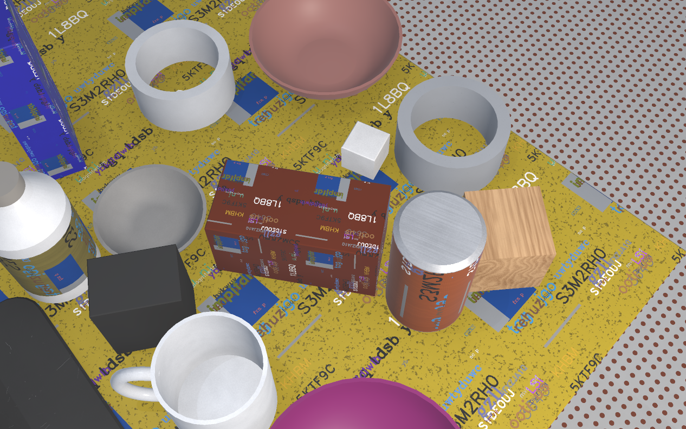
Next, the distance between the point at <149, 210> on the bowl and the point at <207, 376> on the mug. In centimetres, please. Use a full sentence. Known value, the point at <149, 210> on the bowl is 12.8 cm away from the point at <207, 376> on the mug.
The straight-line distance between the point at <149, 210> on the bowl and the point at <207, 376> on the mug is 12.8 cm.
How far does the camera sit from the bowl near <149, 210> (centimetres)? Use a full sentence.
The camera is separated from the bowl near <149, 210> by 54.1 cm.
